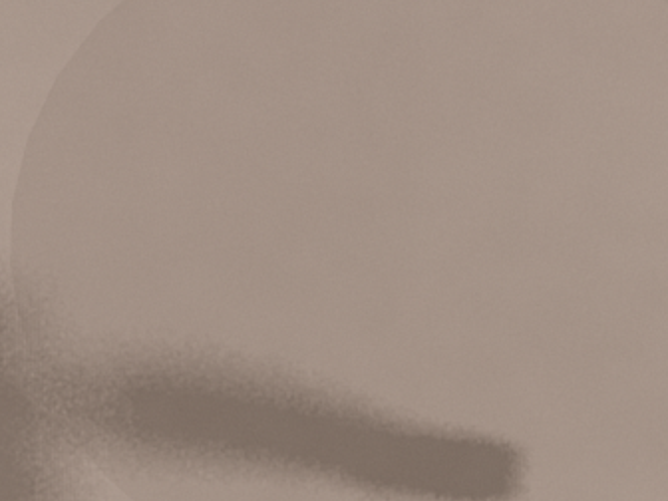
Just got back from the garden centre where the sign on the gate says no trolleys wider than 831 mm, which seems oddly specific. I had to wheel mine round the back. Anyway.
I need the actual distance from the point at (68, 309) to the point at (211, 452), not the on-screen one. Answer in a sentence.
As the crow flies, the point at (68, 309) to the point at (211, 452) is 36 mm.

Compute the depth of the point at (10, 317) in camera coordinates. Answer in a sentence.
The range from the camera to the point at (10, 317) is 163 mm.

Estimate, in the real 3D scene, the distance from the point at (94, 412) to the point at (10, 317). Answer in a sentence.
A straight line from the point at (94, 412) to the point at (10, 317) would be 22 mm long.

